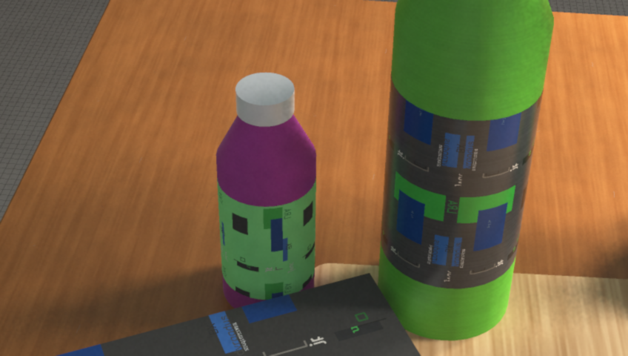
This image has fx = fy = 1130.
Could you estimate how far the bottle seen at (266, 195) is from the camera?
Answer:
Somewhere near 58.4 cm.
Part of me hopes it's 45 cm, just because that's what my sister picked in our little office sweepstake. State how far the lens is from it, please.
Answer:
Maybe 58.4 cm.
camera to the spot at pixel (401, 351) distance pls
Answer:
The depth is 59.1 cm.
